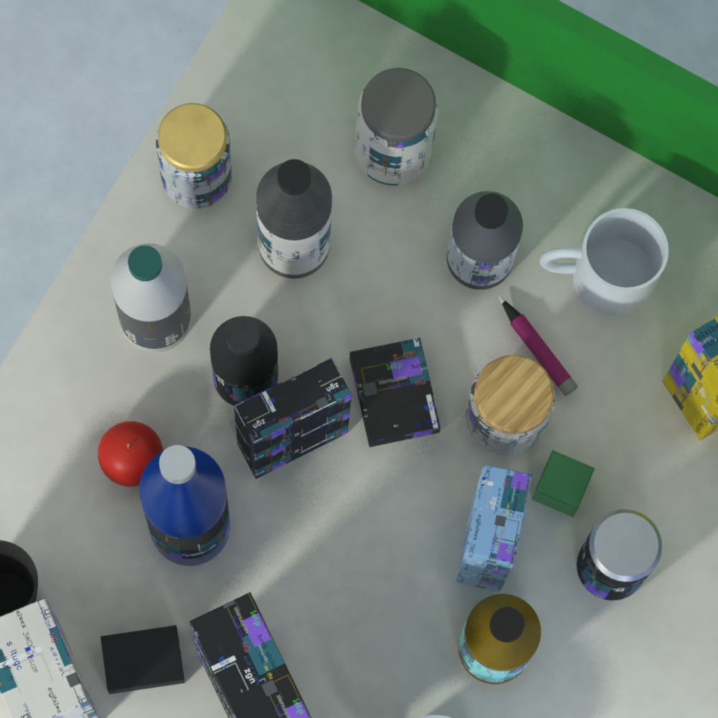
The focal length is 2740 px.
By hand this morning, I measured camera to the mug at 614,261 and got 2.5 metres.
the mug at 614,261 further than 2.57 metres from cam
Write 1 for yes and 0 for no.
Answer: 0
